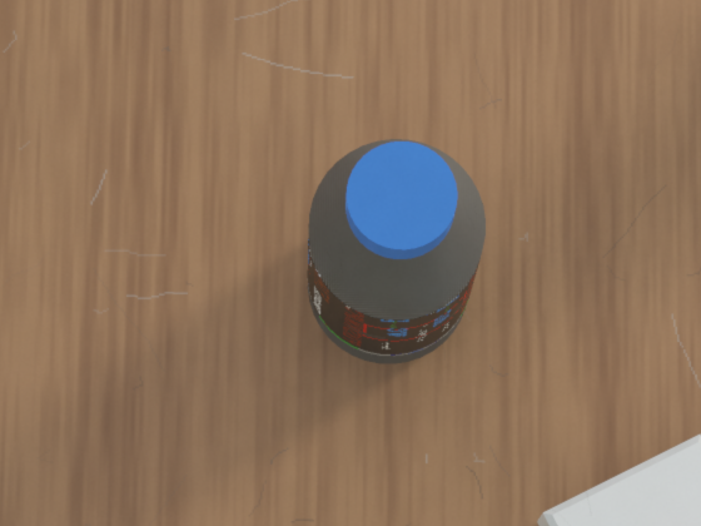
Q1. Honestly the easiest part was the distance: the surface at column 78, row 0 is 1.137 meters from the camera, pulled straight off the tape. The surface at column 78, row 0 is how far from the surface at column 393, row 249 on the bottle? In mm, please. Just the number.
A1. 219

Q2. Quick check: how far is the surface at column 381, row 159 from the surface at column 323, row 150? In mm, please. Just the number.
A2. 150

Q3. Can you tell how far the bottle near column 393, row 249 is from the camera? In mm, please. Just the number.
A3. 974

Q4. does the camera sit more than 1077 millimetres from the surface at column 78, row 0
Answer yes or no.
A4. yes

